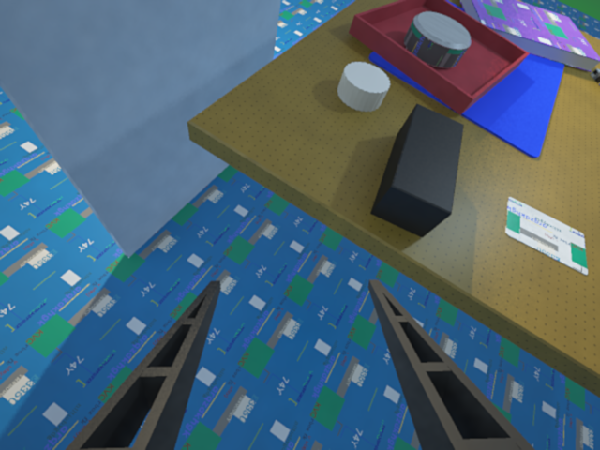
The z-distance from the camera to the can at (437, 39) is 38.1 centimetres.
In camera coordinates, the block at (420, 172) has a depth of 24.5 centimetres.
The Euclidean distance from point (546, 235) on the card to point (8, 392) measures 116.7 centimetres.
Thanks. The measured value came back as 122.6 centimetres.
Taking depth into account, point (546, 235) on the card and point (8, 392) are 122.6 centimetres apart.
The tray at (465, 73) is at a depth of 44.4 centimetres.
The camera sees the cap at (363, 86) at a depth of 33.7 centimetres.
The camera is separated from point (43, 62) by 48.6 centimetres.
